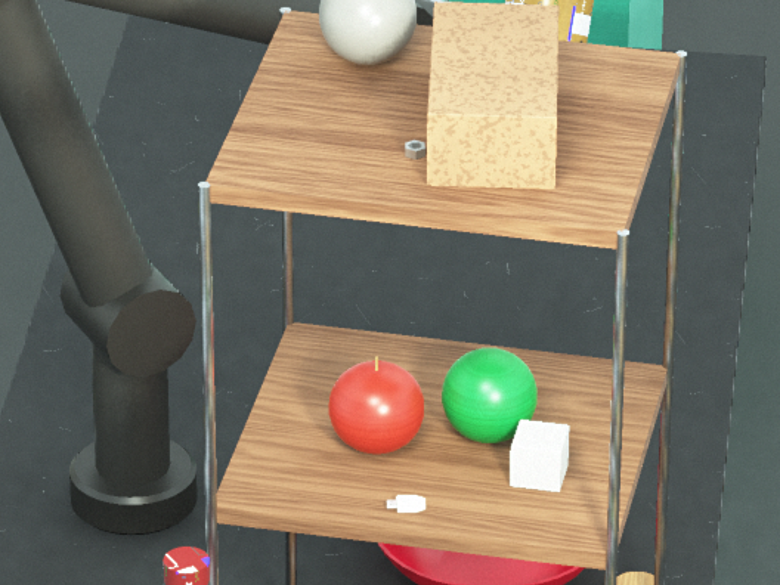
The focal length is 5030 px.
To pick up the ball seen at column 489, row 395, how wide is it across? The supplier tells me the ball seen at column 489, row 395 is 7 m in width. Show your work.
7 m can't be right, so I'll go by the picture.
Depth ≈ 348.1 cm
Edges: (455, 428), (522, 361)
Size in pixels = √((522 - 455)² + (428 - 361)²) = 95 px
Physical size = depth × size in pixels / focal length = 348.1 × 95 / 5030 = 6.6 cm
